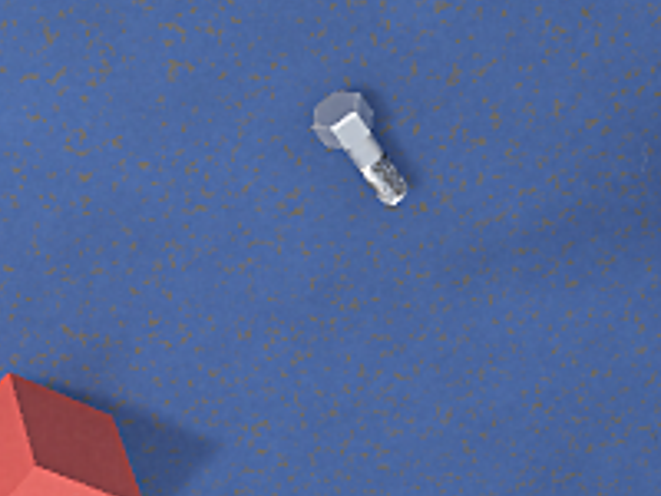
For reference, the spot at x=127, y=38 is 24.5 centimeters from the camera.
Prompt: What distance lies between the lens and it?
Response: 24.5 centimeters.

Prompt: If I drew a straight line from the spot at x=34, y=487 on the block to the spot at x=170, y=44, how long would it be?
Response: About 8.7 centimeters.

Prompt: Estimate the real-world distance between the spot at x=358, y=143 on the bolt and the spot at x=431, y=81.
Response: About 2 centimeters.

